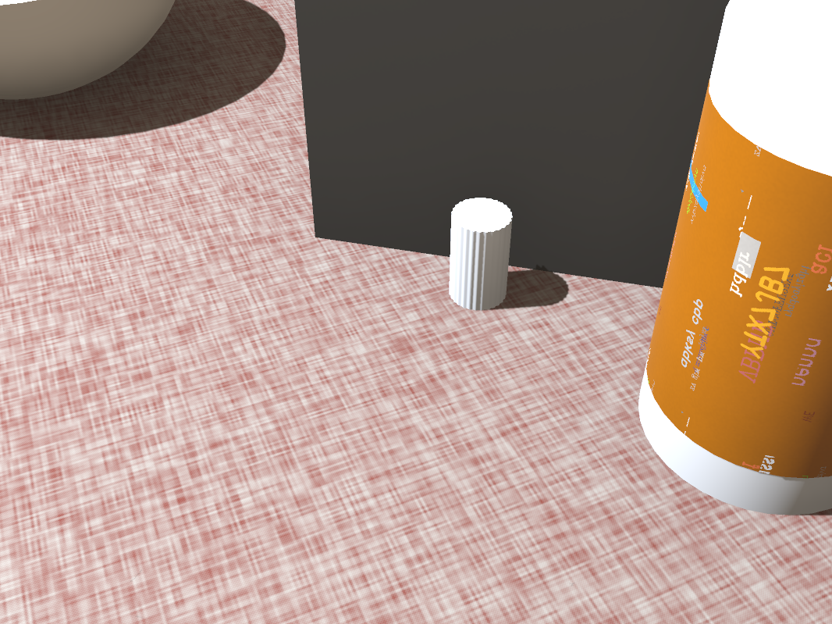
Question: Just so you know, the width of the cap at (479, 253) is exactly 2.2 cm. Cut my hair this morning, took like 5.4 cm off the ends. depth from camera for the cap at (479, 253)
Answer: 34.1 cm

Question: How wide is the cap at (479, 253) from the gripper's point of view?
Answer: 2.2 cm

